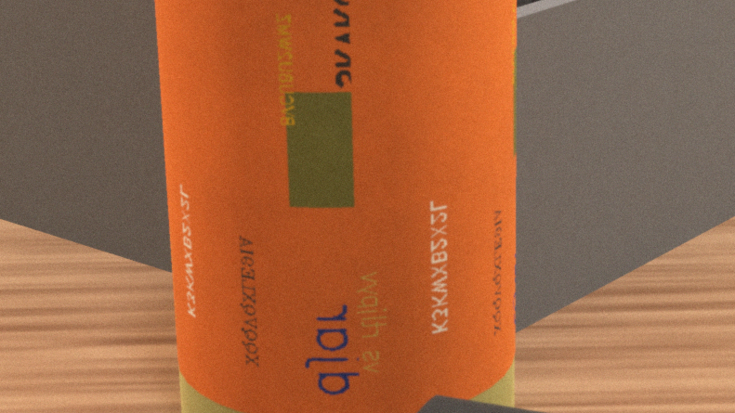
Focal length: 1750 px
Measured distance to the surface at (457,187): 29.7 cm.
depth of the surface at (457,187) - 29.7 cm
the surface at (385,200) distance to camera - 29.1 cm
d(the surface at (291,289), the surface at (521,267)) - 8.8 cm
